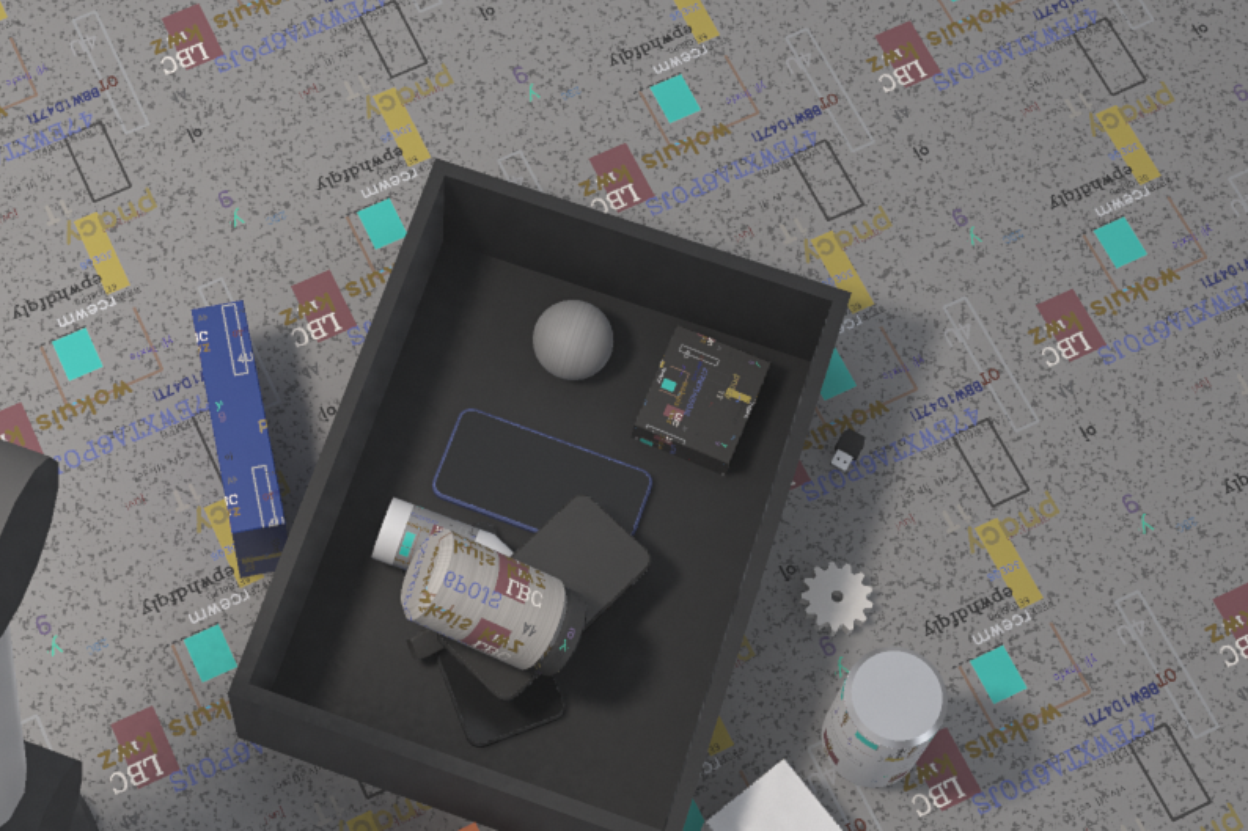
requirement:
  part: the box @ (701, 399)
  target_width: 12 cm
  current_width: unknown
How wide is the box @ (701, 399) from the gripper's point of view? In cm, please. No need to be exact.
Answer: 7 cm
